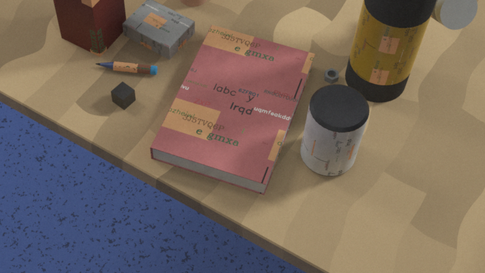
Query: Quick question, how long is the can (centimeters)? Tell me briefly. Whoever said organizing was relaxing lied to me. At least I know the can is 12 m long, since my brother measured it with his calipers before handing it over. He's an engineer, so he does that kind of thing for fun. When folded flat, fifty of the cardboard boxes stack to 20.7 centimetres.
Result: 12 m can't be right. It looks like about 12.5 centimetres.
